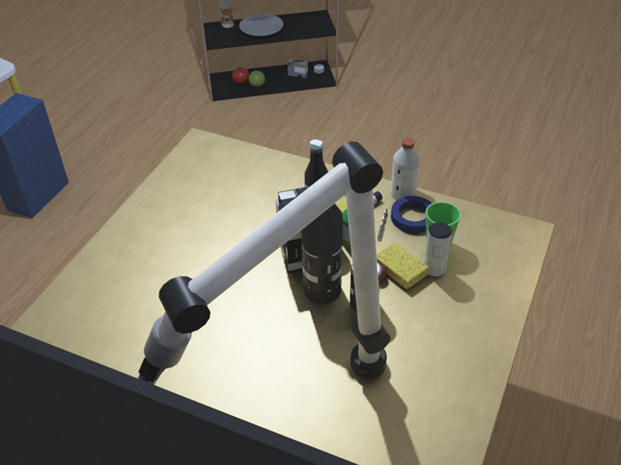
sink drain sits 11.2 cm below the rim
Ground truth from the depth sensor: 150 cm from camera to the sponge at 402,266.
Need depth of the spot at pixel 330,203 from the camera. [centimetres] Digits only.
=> 99.2
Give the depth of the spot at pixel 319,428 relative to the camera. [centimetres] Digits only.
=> 127.6
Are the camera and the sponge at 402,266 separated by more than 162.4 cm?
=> no
